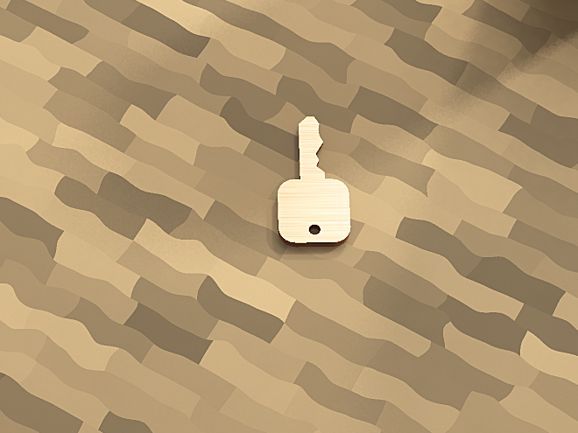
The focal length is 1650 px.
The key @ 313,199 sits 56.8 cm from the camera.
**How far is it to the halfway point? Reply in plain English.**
It works out to 28.4 cm.

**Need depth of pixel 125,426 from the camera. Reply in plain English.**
That's 53.2 cm.

